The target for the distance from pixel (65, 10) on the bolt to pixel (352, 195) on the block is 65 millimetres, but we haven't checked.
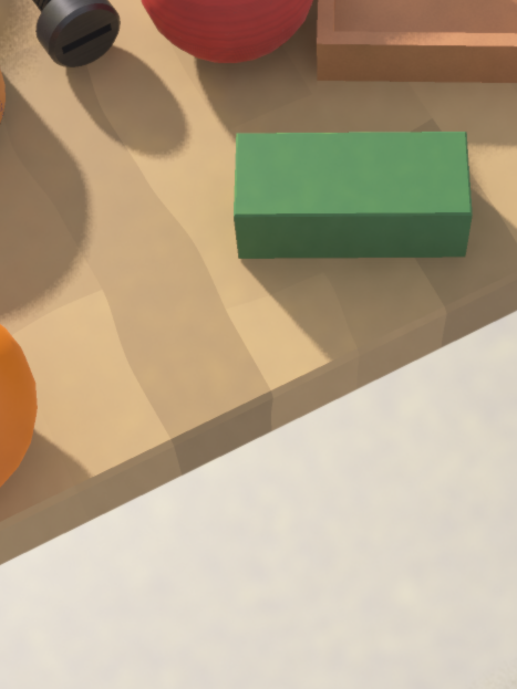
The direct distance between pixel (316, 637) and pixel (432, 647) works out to 102 millimetres.
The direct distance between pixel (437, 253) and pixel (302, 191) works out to 54 millimetres.
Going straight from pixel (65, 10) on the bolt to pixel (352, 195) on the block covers 131 millimetres.
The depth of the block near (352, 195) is 447 millimetres.
